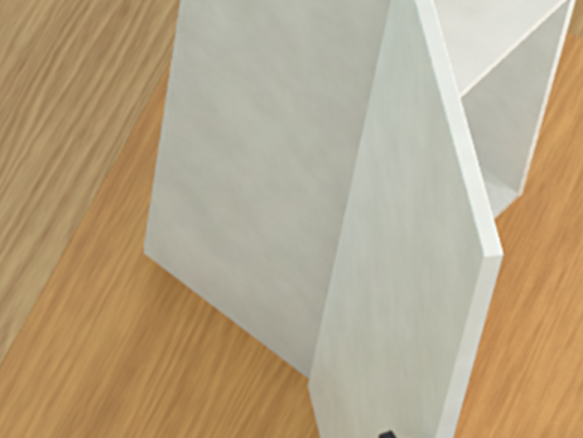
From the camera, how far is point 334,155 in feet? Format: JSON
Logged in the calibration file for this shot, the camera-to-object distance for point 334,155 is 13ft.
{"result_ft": 13}

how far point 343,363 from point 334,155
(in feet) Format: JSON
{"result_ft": 0.7}

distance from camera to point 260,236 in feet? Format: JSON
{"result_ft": 13.6}

